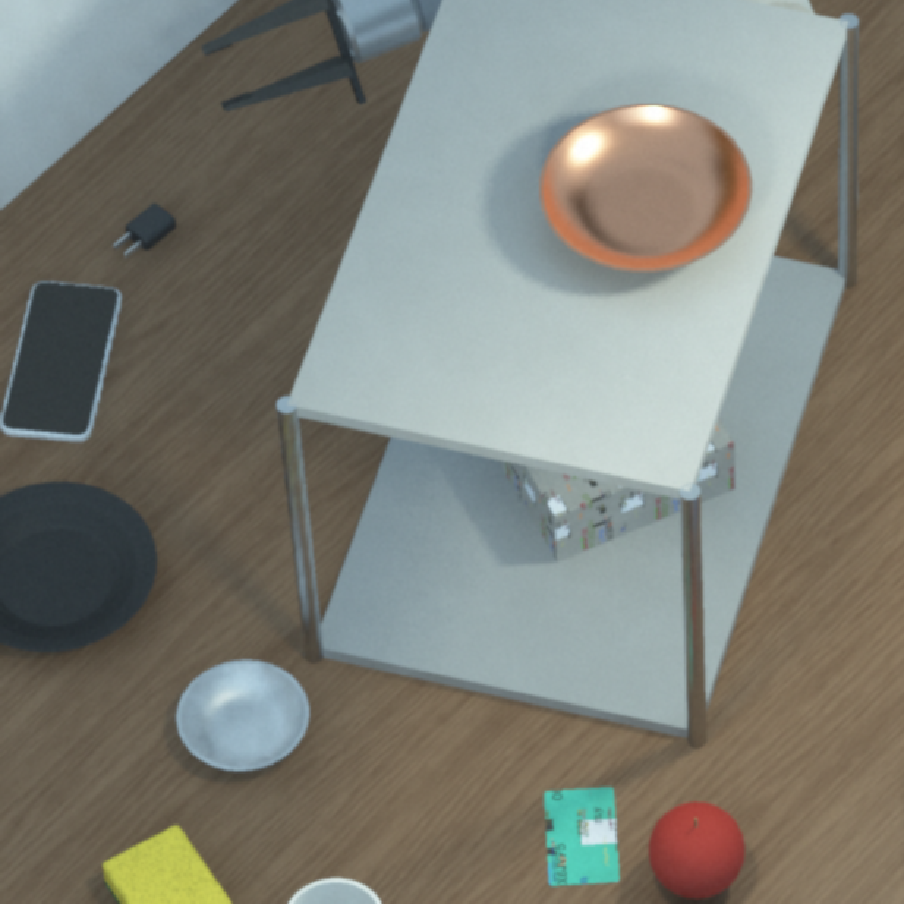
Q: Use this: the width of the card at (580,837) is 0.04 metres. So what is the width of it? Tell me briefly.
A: No need to estimate: it's 0.04 metres.
